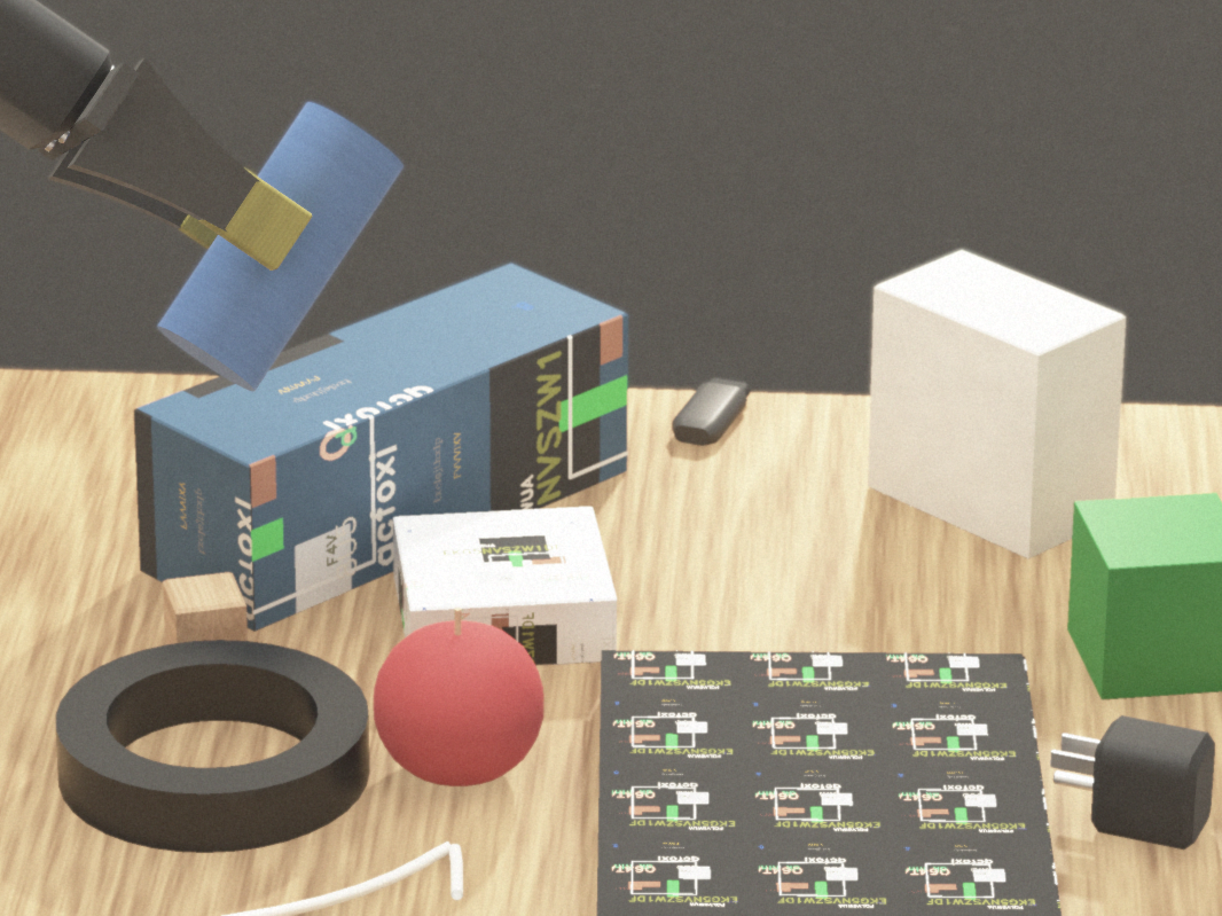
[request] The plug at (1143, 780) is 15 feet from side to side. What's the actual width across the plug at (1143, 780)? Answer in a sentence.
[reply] I think there's been a mix-up: it looks like 0.2 feet, not 15 feet.
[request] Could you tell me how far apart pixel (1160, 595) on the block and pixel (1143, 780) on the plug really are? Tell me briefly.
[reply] Approximately 0.4 feet.
